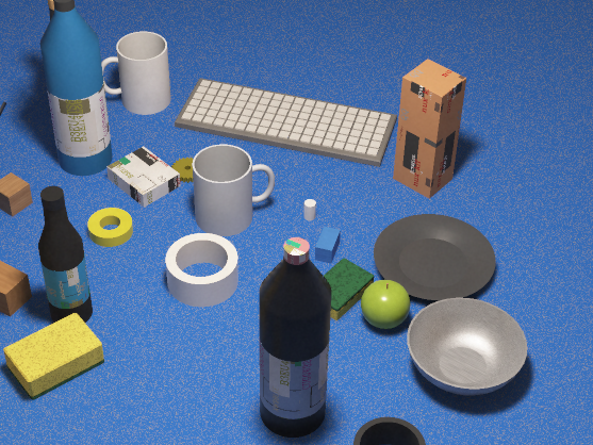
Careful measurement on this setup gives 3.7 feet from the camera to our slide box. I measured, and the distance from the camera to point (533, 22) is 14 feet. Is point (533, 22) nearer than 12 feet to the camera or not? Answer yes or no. No.
